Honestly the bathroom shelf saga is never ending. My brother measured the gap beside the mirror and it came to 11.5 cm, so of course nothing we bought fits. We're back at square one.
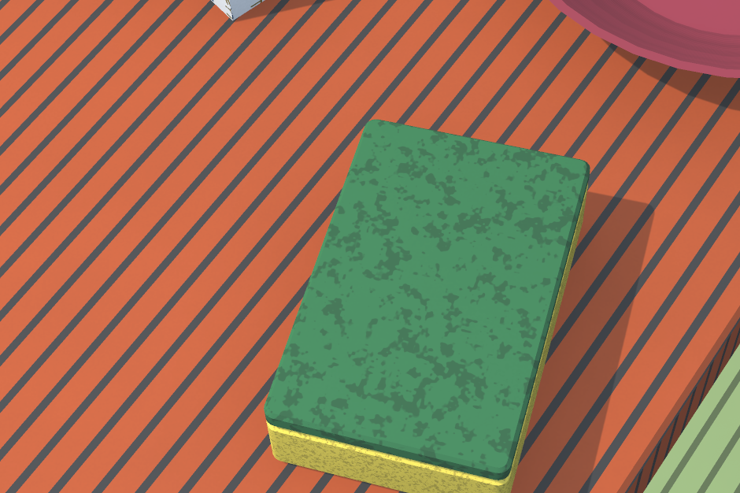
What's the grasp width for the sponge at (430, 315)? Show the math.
Depth ≈ 40.5 cm
Opposite edges: (310, 278), (550, 342)
Apparent size = √((550 - 310)² + (342 - 278)²) = 248 px
Focal length ≈ 1560 px
True size = depth · apparent size / focal length = 40.5 · 248 / 1560 = 6.4 cm
